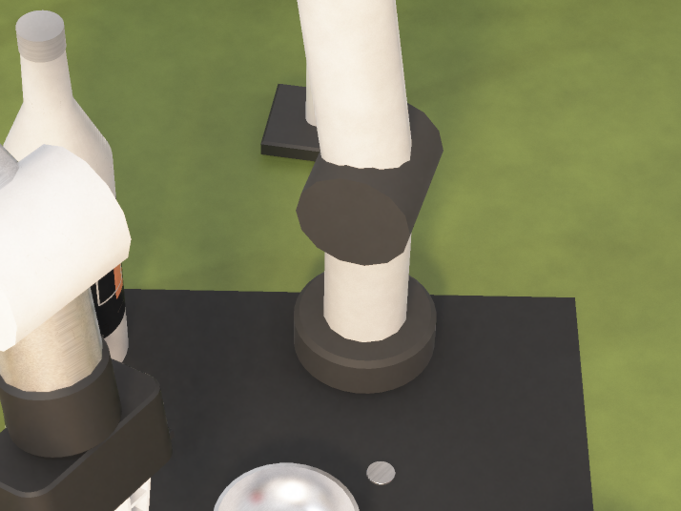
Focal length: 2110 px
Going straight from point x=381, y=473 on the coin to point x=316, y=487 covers 0.05m.
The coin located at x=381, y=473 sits 1.45m from the camera.
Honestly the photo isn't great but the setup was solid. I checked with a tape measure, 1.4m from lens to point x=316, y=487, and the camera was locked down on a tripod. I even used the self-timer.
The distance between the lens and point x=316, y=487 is 1.4m.
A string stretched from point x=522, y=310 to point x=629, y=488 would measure 0.17m.
